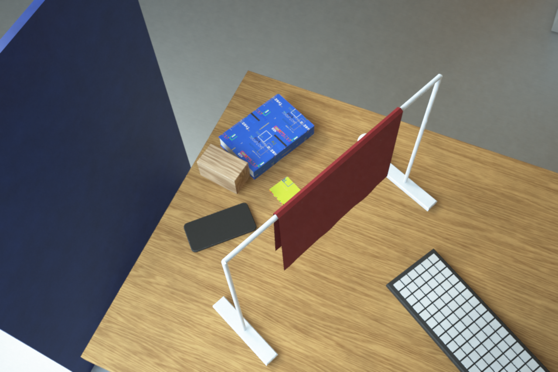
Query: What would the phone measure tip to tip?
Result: approx. 14.7 cm
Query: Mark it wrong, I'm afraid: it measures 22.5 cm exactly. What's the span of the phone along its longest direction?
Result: 22.5 cm
